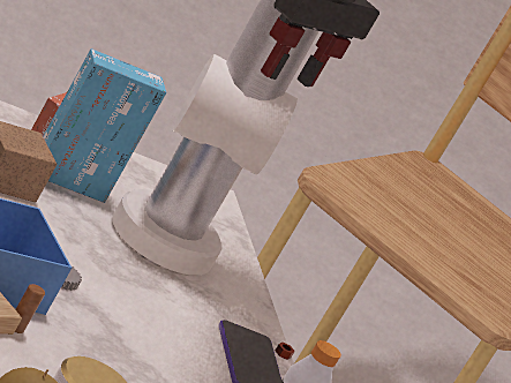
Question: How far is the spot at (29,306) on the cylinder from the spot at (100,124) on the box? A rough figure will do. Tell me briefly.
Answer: roughly 0.4 m

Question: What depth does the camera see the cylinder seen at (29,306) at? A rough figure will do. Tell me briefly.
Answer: Approximately 2.9 m.

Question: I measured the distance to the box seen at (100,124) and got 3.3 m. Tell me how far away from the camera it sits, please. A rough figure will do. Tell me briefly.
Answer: According to the information above, 3.3 m.

